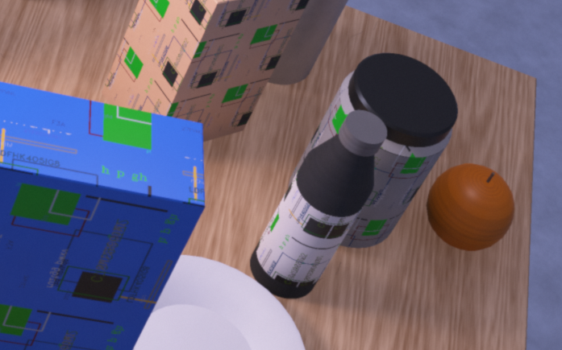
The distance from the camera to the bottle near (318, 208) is 113 cm.
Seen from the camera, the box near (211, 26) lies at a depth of 114 cm.
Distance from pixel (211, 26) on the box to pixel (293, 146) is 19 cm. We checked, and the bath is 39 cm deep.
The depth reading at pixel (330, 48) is 141 cm.
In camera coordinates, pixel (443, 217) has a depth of 127 cm.
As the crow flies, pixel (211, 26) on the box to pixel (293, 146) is 19 cm.
